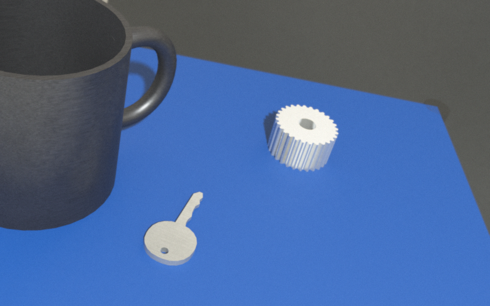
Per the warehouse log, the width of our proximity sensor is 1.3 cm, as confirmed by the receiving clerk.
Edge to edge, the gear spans 3.7 cm.
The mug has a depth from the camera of 25 cm.
